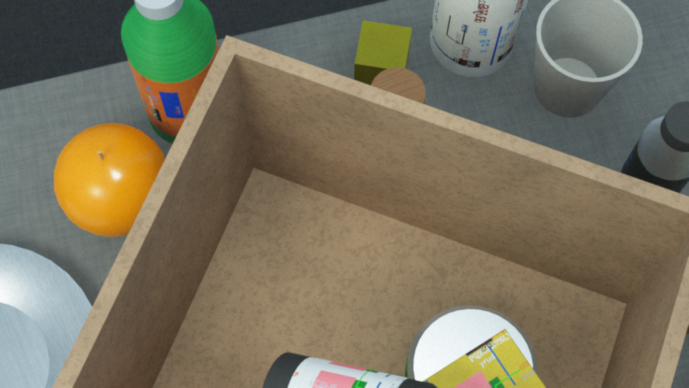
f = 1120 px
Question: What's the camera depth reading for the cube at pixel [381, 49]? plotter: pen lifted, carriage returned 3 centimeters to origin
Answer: 81 centimeters

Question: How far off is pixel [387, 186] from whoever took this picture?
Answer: 74.9 centimeters

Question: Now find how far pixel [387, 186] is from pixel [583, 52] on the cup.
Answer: 20.1 centimeters

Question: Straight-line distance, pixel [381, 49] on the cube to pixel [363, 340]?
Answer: 21 centimeters

